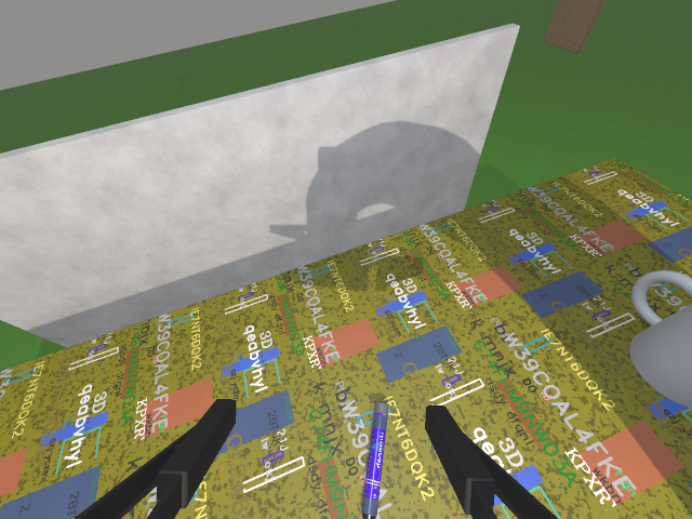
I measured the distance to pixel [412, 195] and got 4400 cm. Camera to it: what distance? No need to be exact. 4400 cm can't be right. It looks like about 76 cm.
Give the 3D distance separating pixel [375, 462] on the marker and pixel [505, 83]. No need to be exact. around 259 cm
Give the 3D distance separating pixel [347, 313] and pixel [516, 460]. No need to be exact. around 20 cm
